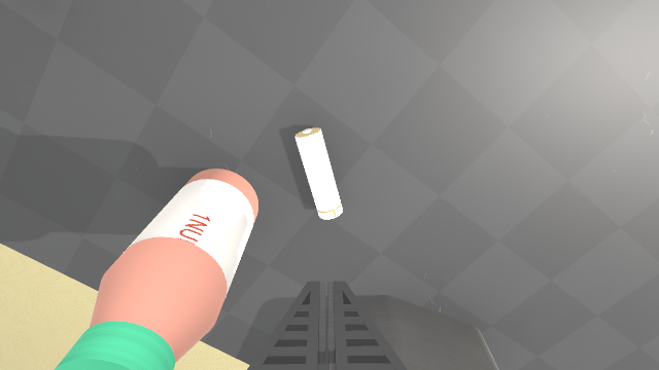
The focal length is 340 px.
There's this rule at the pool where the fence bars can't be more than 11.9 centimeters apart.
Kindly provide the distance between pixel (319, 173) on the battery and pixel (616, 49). 15.9 centimeters
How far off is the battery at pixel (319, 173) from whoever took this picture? 18.2 centimeters
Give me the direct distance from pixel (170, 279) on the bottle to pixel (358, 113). 11.8 centimeters
